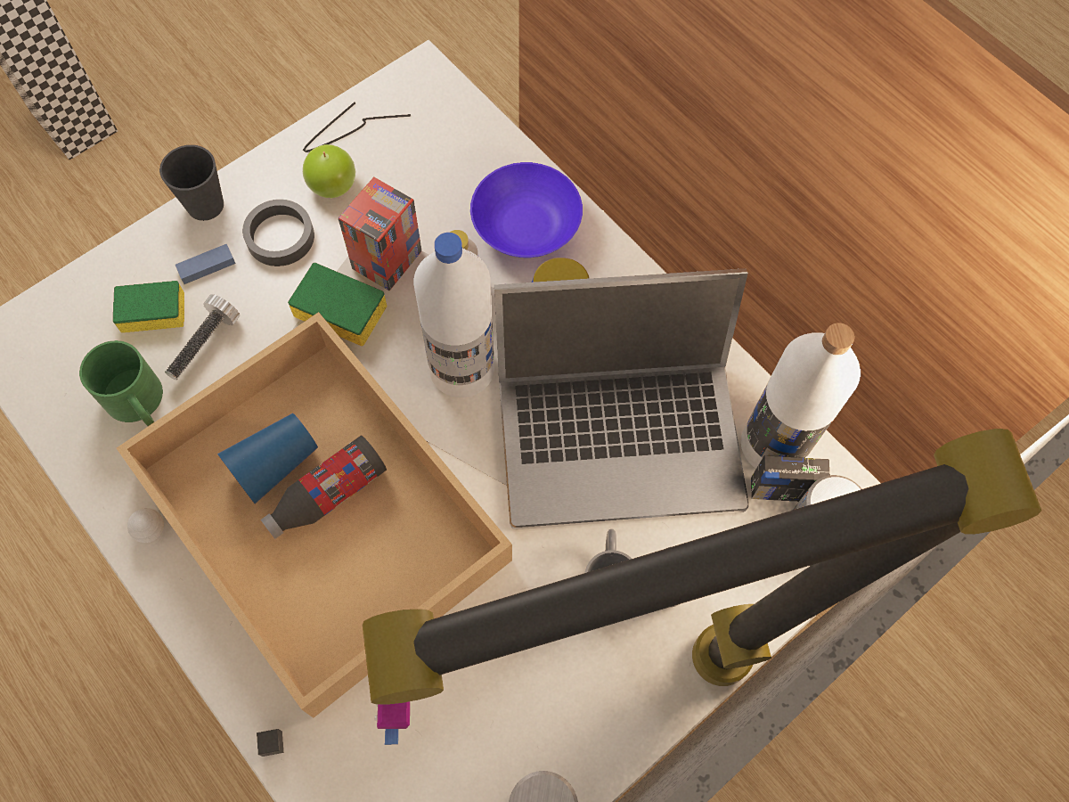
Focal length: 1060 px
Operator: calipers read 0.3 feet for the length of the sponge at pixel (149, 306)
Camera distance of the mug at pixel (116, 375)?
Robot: about 4.5 feet
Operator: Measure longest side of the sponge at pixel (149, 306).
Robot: 0.3 feet
